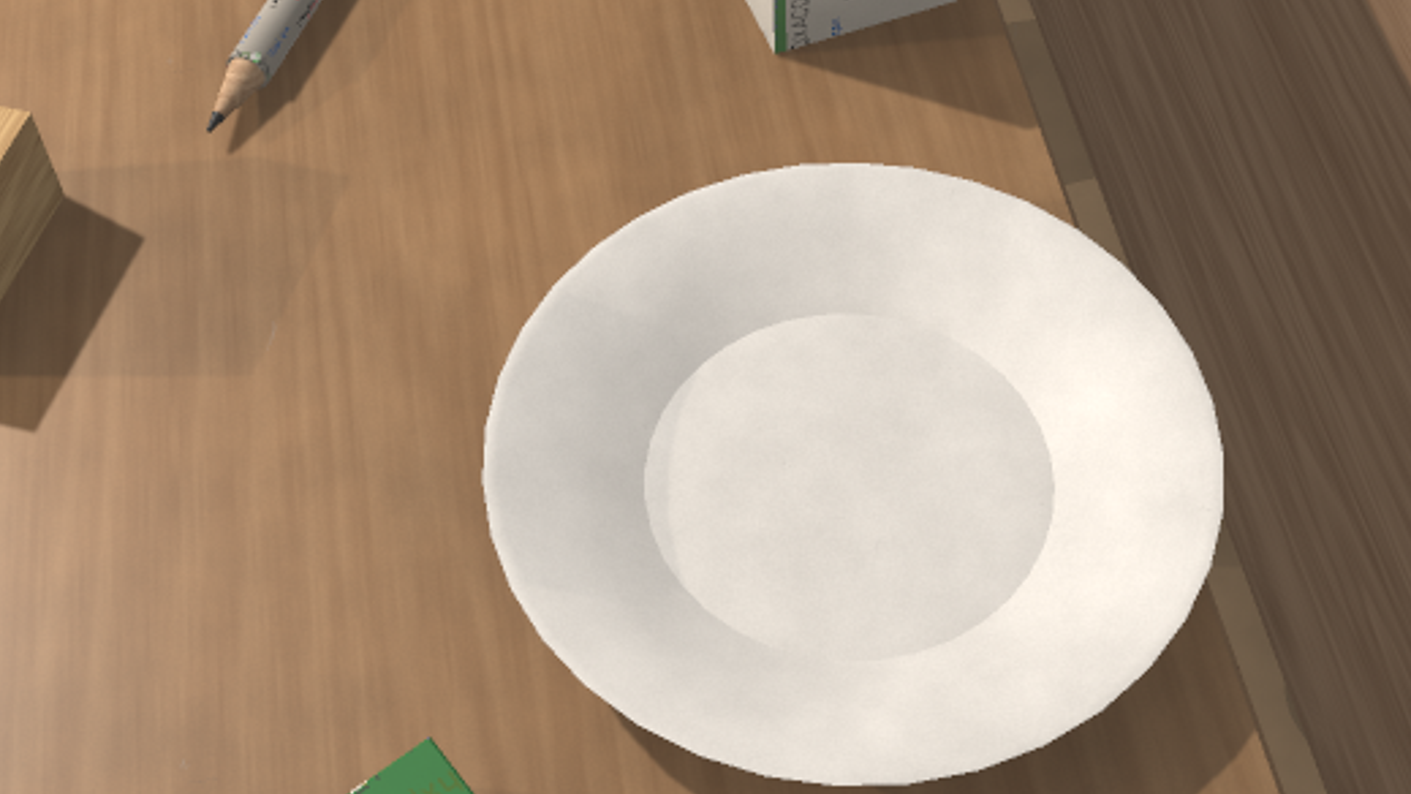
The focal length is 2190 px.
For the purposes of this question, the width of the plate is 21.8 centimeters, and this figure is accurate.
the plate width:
21.8 centimeters
